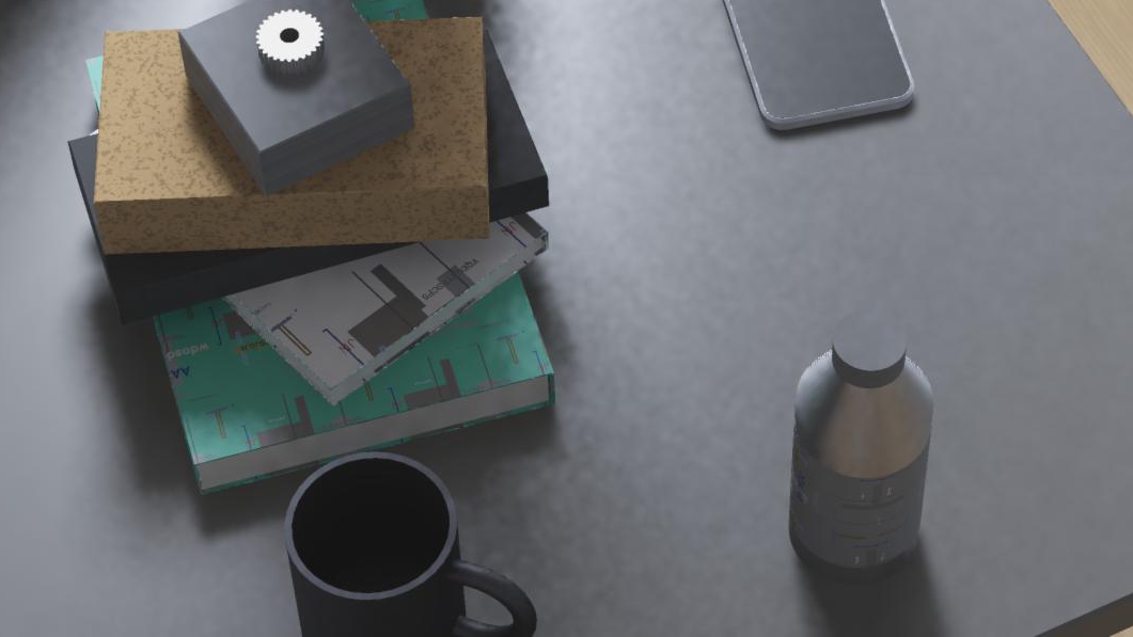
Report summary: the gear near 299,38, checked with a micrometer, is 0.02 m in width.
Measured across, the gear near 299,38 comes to 0.02 m.
